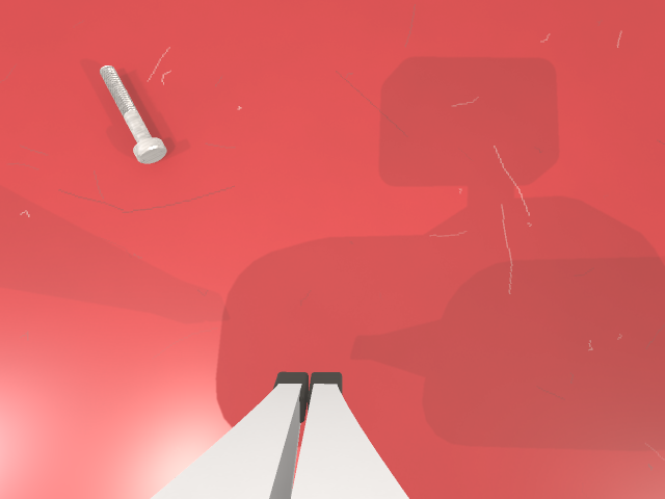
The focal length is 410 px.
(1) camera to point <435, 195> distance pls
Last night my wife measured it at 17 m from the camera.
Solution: About 16.7 cm, going by the photo. Is 17 m a typo?
